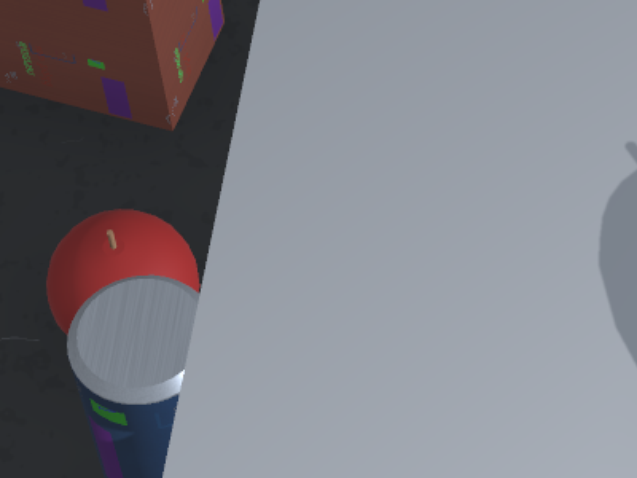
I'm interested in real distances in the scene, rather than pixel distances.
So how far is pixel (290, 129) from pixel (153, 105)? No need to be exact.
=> It comes to 0.44 m.
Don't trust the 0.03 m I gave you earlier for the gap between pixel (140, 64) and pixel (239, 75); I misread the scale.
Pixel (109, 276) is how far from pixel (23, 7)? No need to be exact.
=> The distance is about 0.13 m.
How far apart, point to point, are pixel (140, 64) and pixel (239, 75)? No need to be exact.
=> I get 0.06 m.
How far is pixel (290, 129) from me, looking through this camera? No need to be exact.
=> About 0.69 m from the camera.
